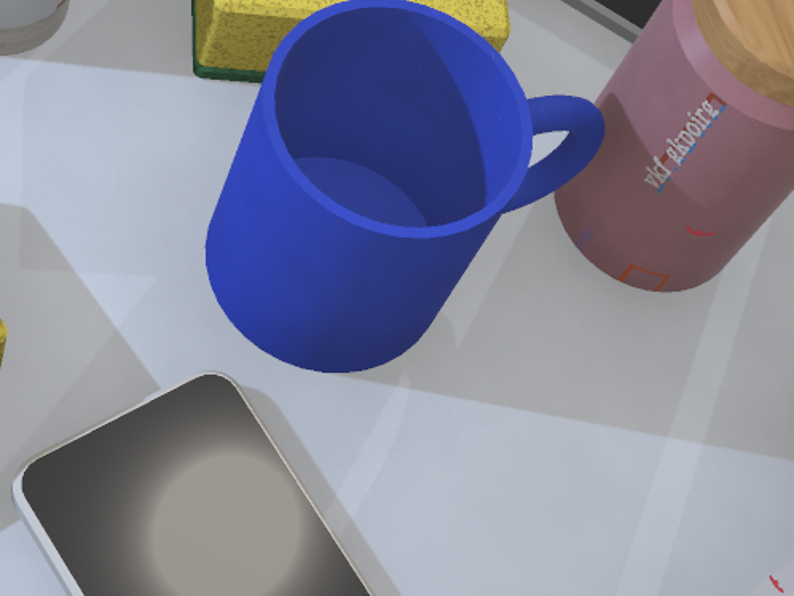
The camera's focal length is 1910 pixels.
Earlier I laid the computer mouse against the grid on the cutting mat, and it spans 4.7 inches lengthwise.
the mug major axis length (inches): 4.3
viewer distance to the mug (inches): 22.2
